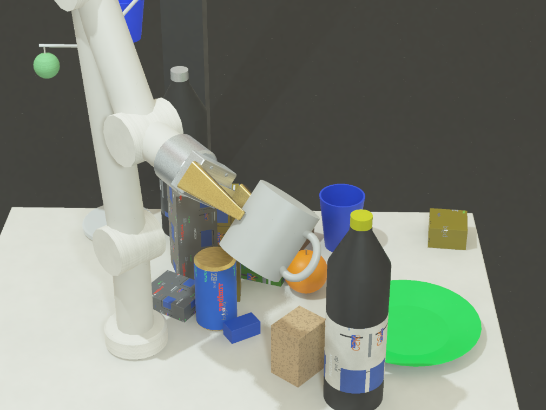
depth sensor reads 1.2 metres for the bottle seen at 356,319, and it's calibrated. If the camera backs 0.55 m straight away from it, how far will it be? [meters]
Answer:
1.75 m.
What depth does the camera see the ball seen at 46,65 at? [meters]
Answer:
Roughly 1.44 m.
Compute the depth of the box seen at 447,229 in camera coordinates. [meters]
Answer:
Roughly 1.53 m.
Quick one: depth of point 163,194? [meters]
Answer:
Roughly 1.55 m.
